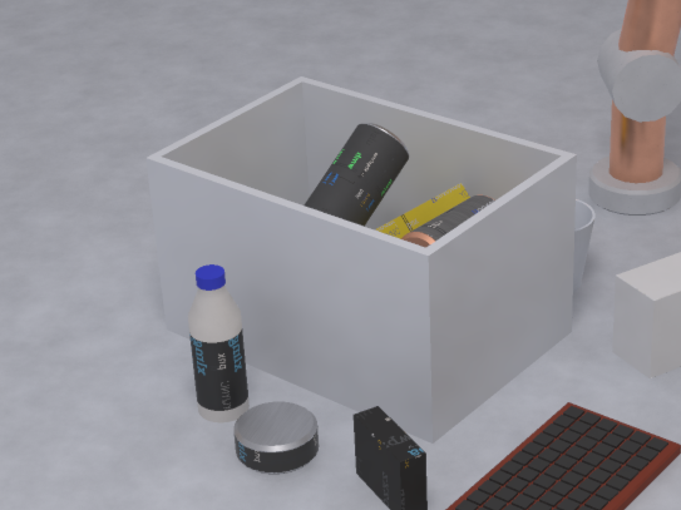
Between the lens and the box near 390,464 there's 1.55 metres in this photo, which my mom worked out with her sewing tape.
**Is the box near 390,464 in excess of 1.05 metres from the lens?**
Yes.

